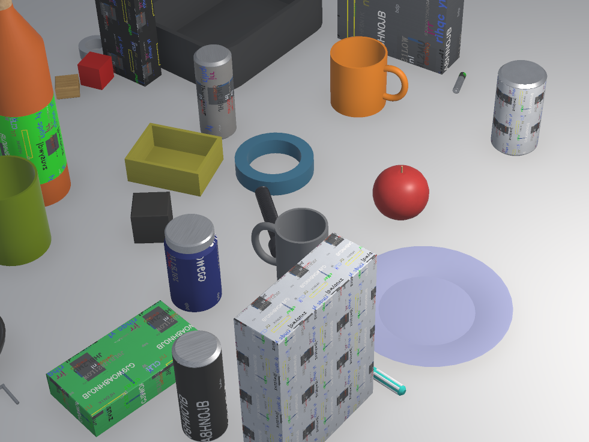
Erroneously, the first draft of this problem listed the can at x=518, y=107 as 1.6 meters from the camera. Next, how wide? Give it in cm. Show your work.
Depth ≈ 169.0 cm
Edges: (494, 105), (542, 110)
Span in pixels = sqrt((542 - 494)^2 + (110 - 105)^2) = 48 px
Focal length ≈ 1230 px
Physical span = depth * span in pixels / focal length = 169.0 * 48 / 1230 = 6.6 cm
